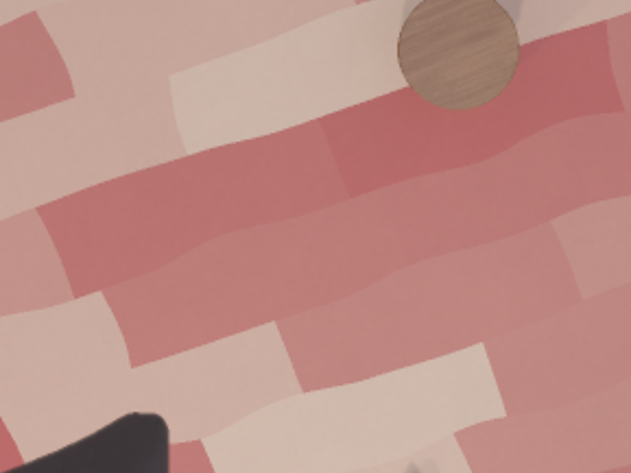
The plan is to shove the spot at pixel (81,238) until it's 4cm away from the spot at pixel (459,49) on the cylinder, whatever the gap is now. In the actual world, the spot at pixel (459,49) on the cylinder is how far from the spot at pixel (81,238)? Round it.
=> Around 13cm
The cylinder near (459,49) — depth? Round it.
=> Around 32cm
